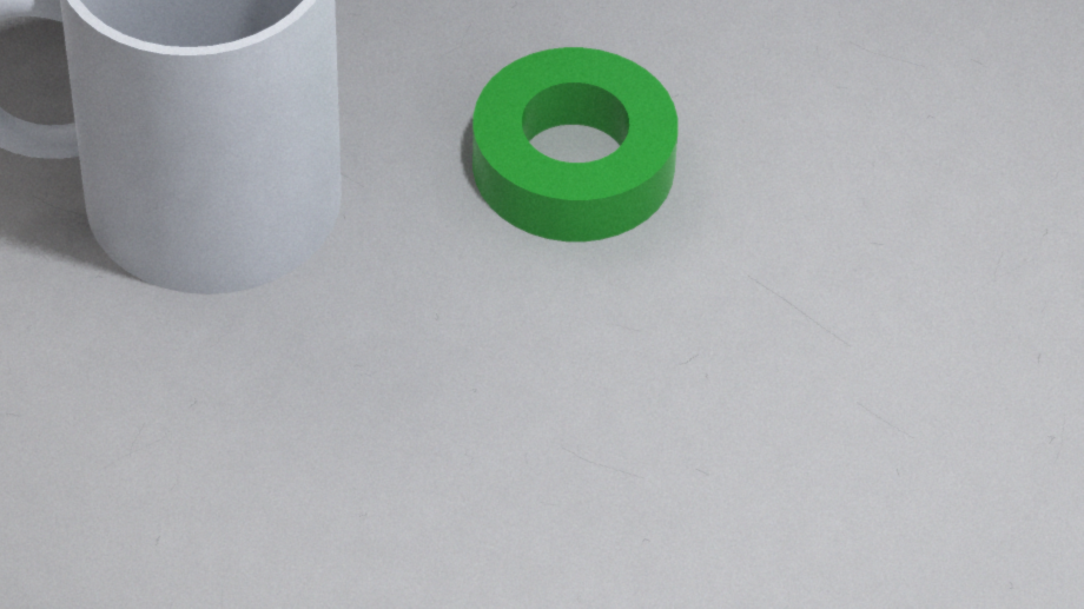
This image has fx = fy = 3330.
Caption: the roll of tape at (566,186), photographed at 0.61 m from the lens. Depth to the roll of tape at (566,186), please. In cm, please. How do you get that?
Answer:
Depth = 61.0 cm, as given
So the depth is 61.0 cm.
